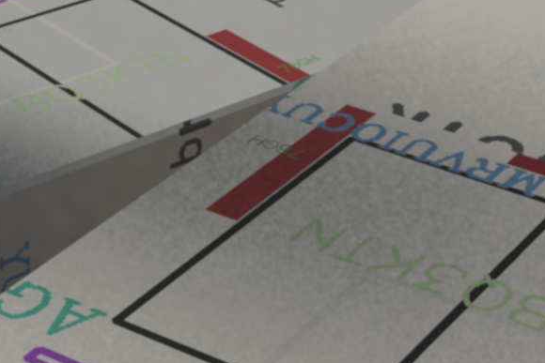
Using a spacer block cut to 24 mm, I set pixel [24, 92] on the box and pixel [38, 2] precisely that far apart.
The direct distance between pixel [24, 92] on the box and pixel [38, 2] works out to 24 mm.
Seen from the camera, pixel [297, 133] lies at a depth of 127 mm.
